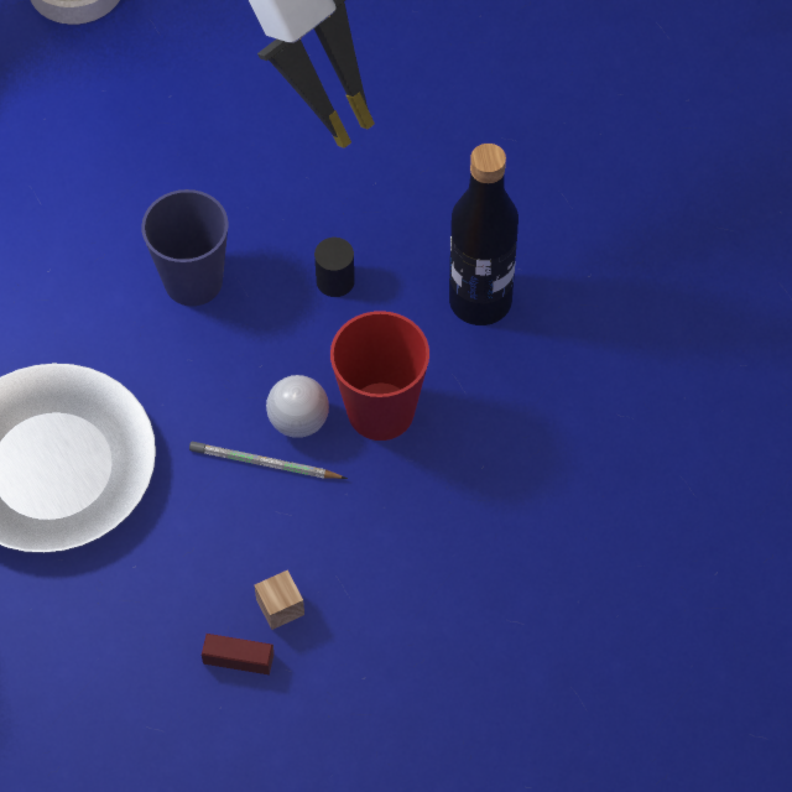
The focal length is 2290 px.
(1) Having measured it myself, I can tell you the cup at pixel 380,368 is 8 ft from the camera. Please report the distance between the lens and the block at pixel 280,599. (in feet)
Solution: Roughly 8 ft
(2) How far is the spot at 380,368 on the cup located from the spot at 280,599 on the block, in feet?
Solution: Roughly 1 ft
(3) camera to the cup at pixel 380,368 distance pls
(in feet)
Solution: 8 ft
